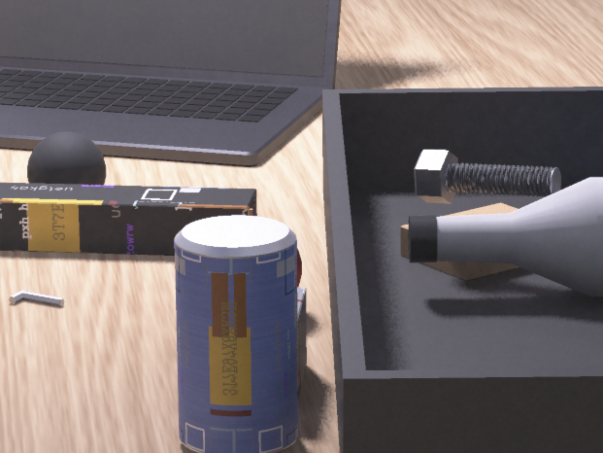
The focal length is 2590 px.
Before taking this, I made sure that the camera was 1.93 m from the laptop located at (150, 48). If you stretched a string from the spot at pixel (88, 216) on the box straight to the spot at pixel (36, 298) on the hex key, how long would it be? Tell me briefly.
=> Straight line: 0.1 m.
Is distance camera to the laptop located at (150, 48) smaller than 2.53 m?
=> yes
